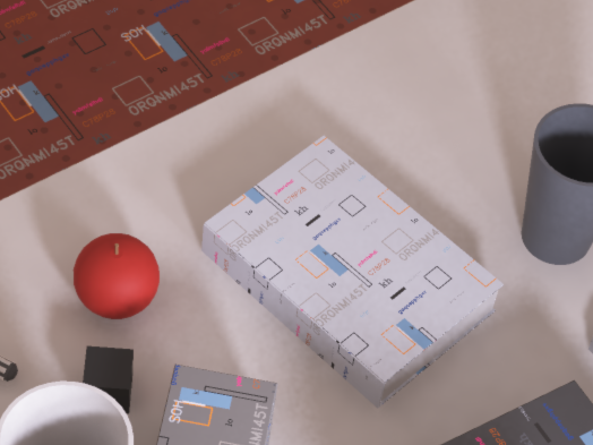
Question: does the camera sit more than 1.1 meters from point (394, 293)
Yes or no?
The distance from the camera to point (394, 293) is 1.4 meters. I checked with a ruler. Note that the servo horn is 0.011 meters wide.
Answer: yes

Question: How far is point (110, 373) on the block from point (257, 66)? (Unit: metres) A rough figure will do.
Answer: approximately 1.2 meters

